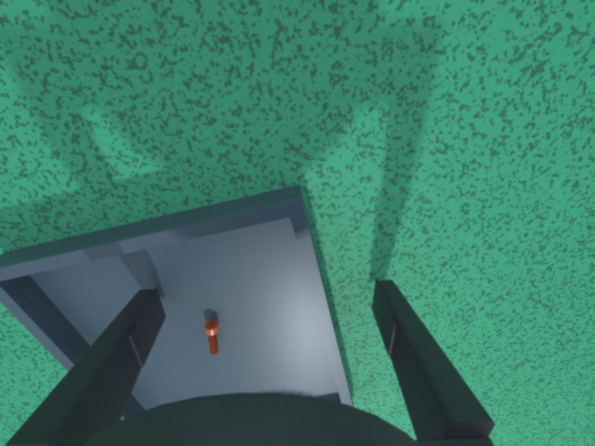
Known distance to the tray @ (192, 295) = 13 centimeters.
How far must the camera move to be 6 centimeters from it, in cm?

7 centimeters

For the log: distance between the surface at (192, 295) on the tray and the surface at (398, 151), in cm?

10.1 centimeters

